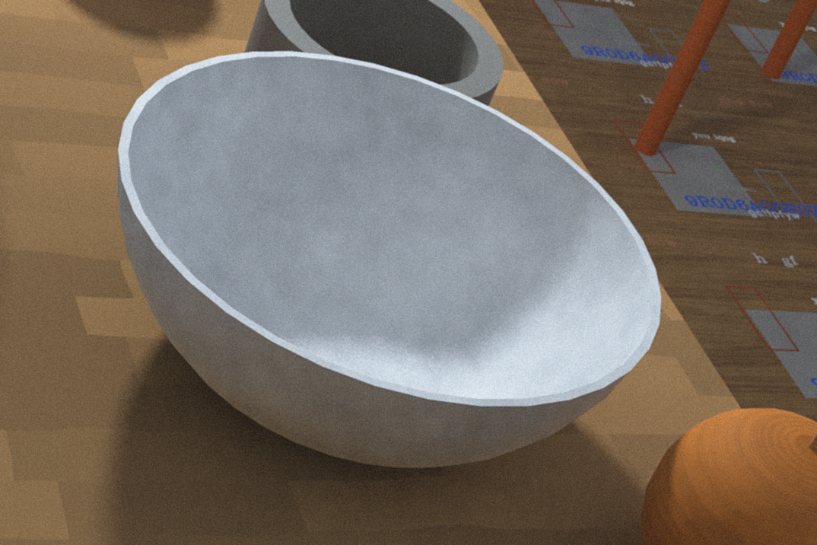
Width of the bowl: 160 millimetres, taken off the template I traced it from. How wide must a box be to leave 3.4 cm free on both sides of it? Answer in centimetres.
22.8 cm

